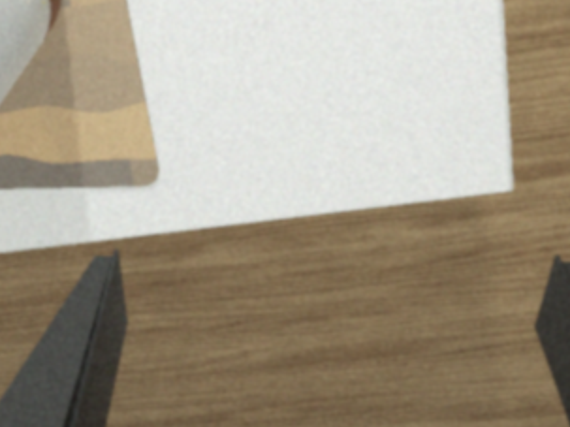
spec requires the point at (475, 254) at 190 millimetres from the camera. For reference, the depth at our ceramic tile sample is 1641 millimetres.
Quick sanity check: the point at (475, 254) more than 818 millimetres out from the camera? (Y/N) Y.
